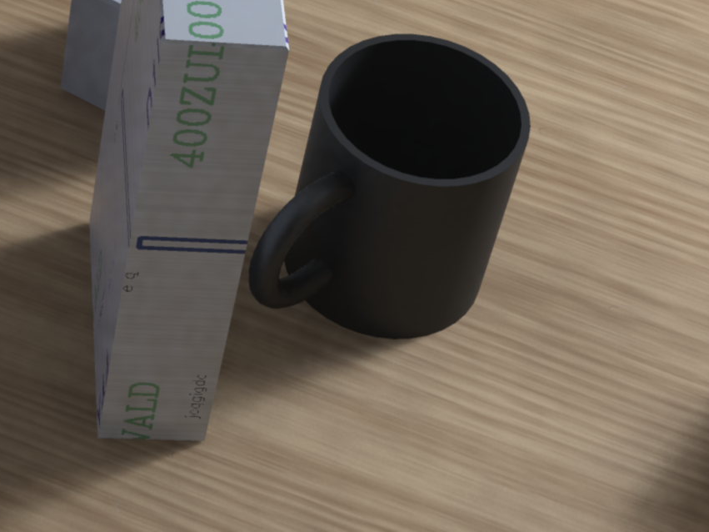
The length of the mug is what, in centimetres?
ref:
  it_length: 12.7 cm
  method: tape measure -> 12.7
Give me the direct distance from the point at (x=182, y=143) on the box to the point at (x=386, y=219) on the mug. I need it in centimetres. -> 15.1
